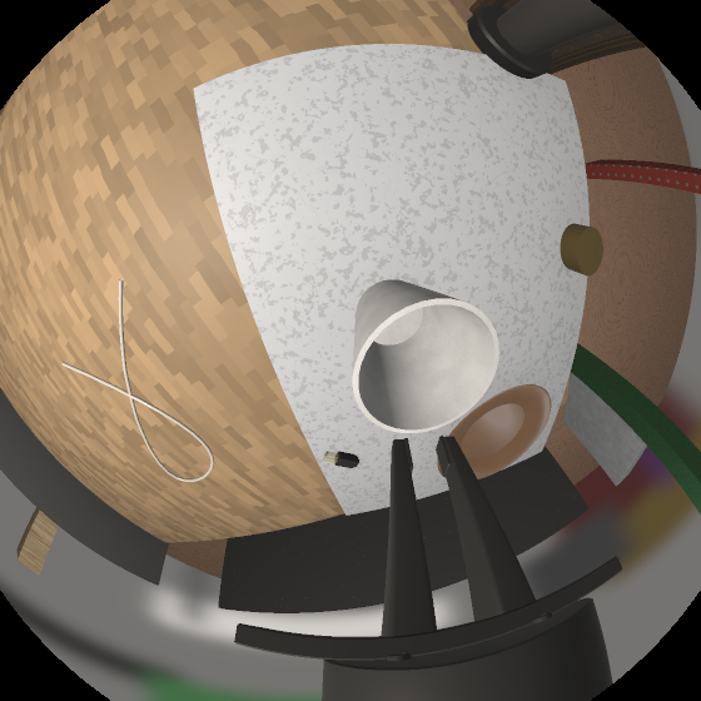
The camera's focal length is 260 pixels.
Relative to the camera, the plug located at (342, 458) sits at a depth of 28.4 centimeters.
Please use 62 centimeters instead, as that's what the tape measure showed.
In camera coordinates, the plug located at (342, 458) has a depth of 62 centimeters.
